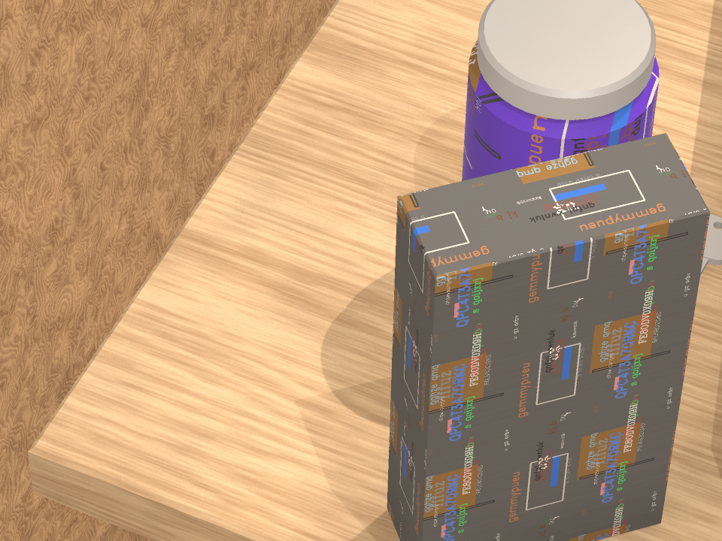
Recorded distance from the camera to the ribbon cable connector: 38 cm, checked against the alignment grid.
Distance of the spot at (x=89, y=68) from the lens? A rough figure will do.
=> 138 cm
